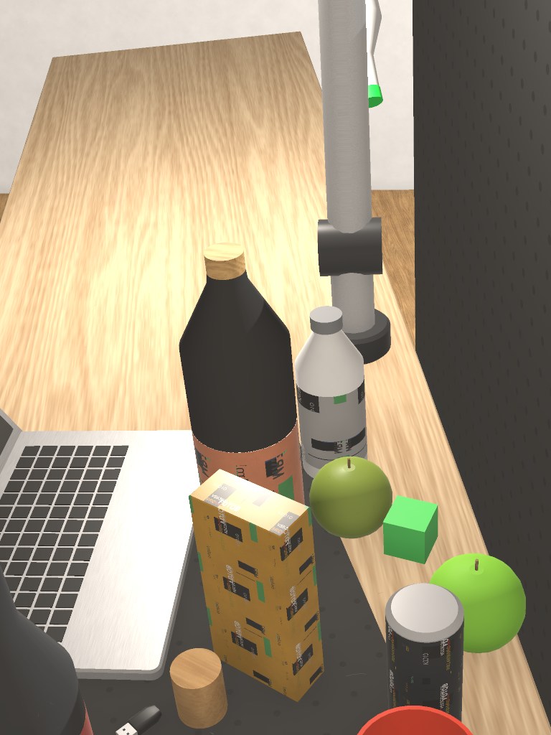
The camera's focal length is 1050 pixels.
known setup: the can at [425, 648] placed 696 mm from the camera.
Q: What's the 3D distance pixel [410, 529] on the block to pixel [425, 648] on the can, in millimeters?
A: 229
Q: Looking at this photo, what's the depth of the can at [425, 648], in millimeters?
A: 696
